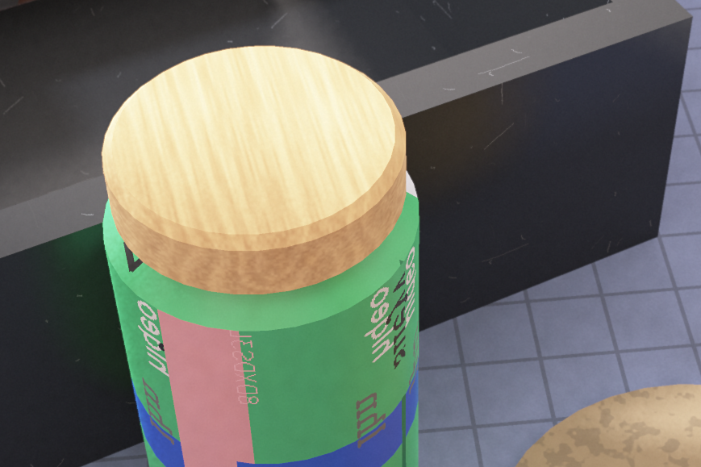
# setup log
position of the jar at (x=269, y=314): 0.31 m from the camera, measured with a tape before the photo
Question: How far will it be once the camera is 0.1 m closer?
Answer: 0.21 m.

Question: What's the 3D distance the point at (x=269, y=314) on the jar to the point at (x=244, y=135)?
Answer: 0.037 m.

